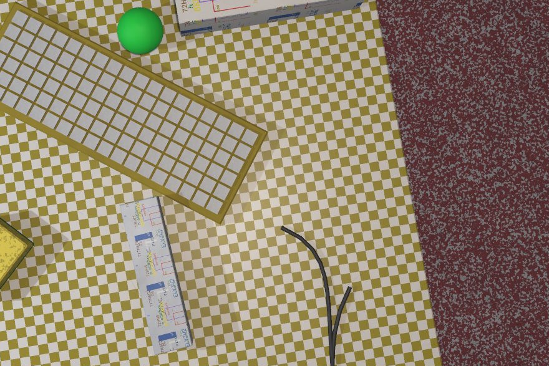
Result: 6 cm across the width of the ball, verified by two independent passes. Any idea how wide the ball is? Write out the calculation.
True size ≈ 6.0 cm (your figure)
Answer: 6.0 cm
